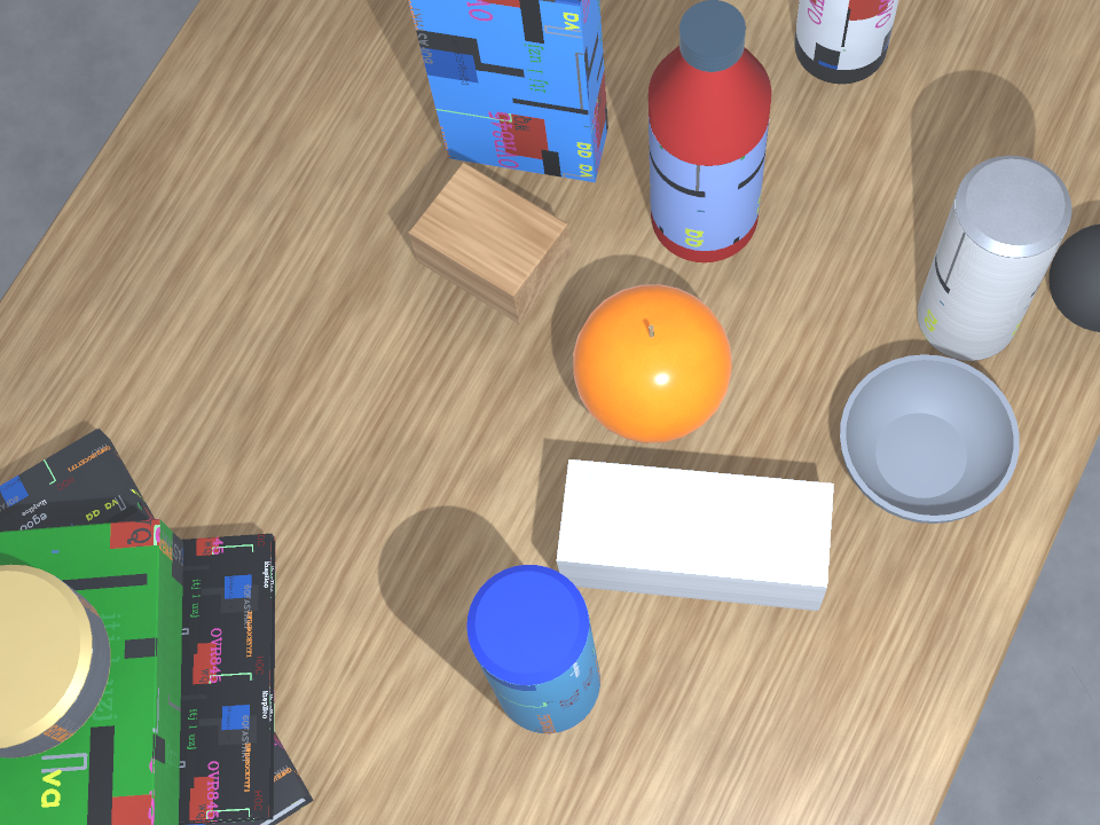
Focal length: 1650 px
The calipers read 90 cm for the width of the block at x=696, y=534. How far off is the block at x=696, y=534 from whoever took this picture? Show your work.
90 cm can't be right, so I'll go by the picture.
Physical size ≈ 6.6 cm
Edges: (689, 597), (701, 471)
Size in pixels = √((701 - 689)² + (597 - 471)²) = 127 px
Depth = focal length · physical size / size in pixels = 1650 · 6.6 / 127 = 85.7 cm
